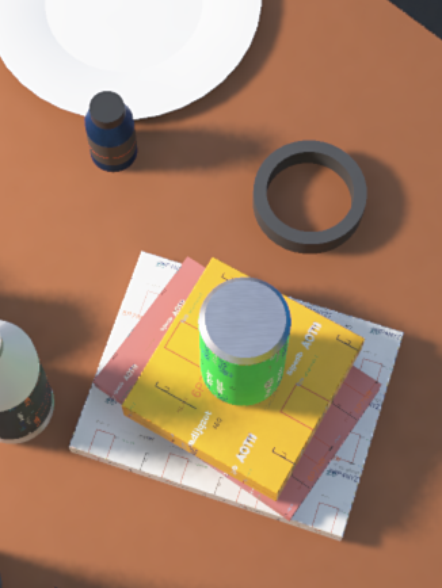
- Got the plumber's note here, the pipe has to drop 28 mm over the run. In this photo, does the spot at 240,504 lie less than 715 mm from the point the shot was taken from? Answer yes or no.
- no
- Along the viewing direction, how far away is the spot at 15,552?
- 1117 mm
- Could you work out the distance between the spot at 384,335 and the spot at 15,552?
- 351 mm
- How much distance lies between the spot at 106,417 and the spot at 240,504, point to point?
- 130 mm
